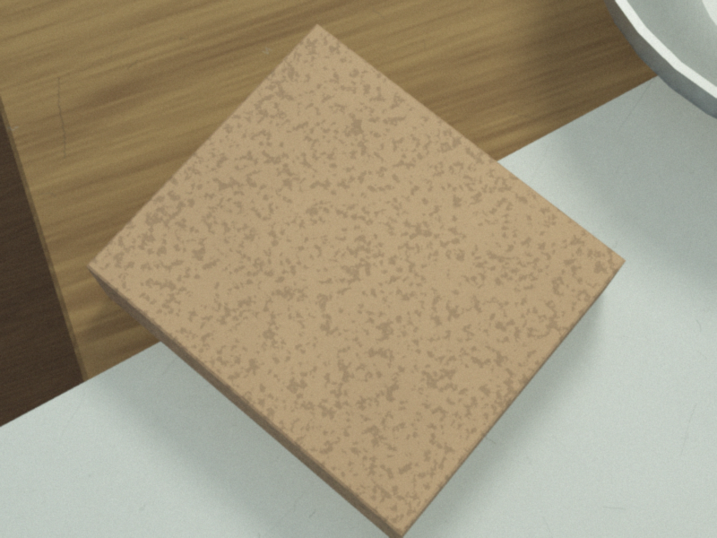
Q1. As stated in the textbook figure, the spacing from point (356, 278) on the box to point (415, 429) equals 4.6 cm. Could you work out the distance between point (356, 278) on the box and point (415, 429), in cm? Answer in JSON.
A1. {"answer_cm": 4.6}

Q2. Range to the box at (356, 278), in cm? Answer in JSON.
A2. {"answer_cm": 34.3}

